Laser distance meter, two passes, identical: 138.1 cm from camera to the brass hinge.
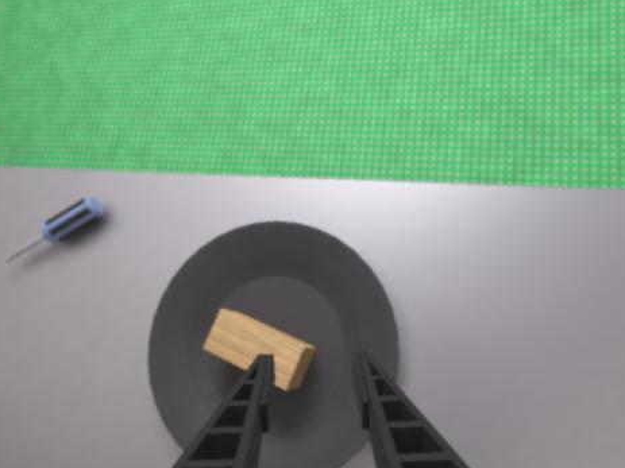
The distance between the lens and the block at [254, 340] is 35 cm.
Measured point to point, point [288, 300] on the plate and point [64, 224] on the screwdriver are 24.8 cm apart.
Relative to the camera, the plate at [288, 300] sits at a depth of 39.8 cm.
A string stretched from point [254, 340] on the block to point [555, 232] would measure 26.4 cm.
